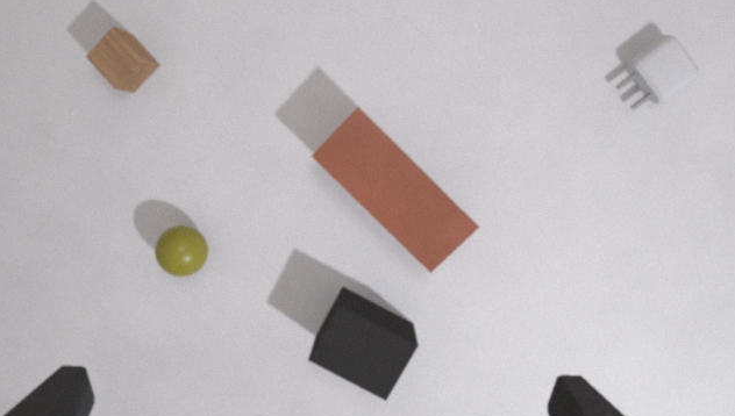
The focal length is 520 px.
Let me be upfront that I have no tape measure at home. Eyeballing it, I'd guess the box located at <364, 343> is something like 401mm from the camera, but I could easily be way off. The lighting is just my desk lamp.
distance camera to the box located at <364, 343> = 392mm
